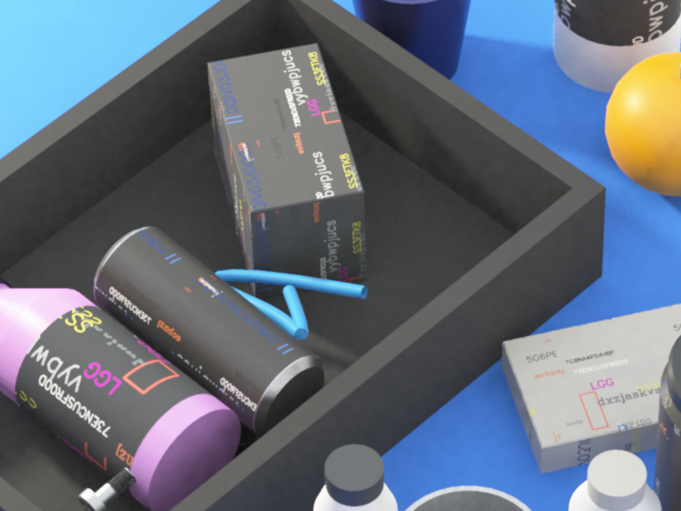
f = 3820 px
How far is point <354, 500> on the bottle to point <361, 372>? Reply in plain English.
The straight-line distance between point <354, 500> on the bottle and point <361, 372> is 0.12m.
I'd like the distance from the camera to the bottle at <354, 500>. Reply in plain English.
The depth of the bottle at <354, 500> is 1.93m.
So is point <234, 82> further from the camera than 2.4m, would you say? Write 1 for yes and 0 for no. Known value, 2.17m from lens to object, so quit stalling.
0
